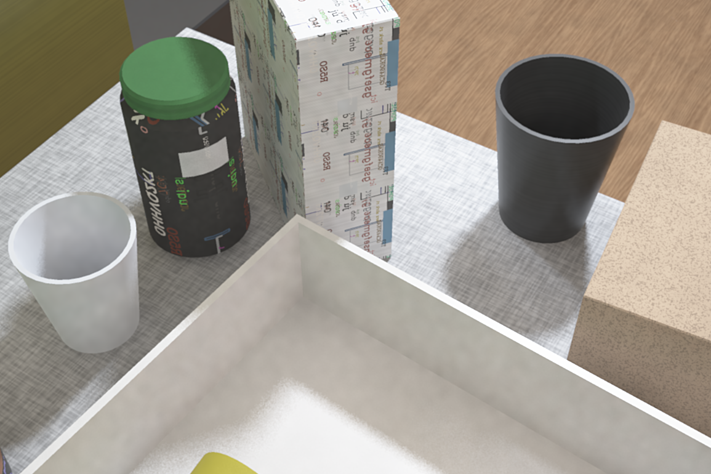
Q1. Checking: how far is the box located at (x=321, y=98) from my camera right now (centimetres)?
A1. 56.7 cm

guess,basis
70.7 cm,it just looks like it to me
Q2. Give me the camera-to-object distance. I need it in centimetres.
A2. 56.7 cm

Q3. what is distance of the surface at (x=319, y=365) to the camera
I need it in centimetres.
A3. 62.7 cm

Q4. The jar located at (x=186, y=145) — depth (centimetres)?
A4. 60.9 cm

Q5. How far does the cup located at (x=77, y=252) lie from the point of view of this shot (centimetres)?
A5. 64.3 cm

